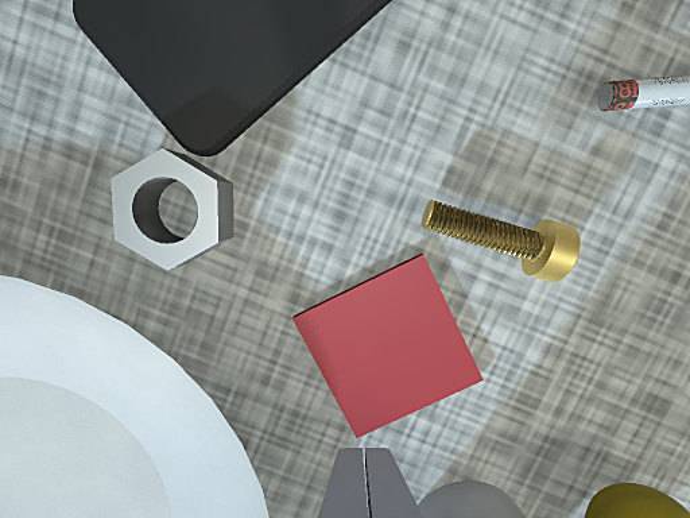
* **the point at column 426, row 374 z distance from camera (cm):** 16.9
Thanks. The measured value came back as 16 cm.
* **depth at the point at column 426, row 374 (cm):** 16
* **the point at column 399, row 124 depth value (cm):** 15
